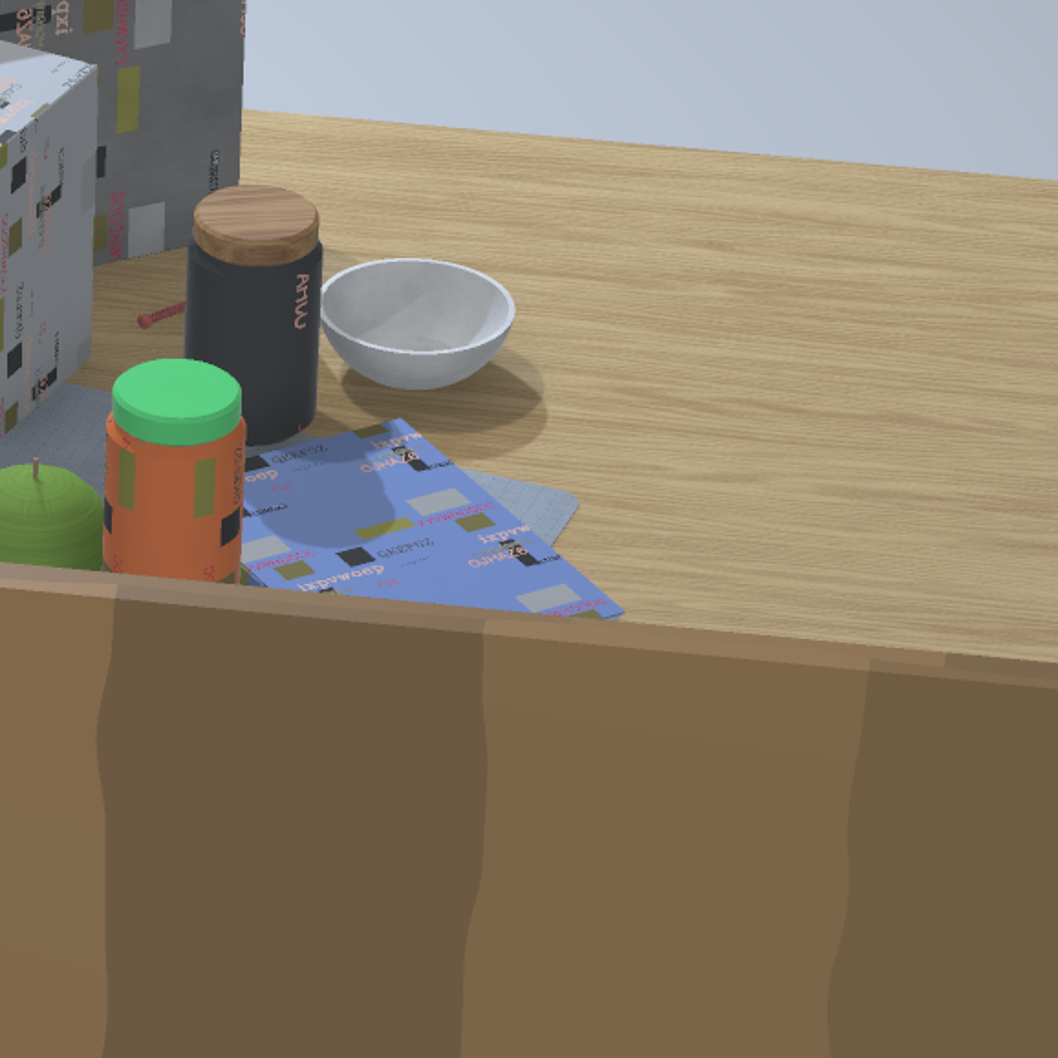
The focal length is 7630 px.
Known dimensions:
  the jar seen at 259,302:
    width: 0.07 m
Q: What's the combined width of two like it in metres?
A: 0.14 m
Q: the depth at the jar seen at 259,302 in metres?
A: 3.98 m
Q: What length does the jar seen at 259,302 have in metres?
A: 0.14 m
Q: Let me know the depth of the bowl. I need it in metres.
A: 4.13 m
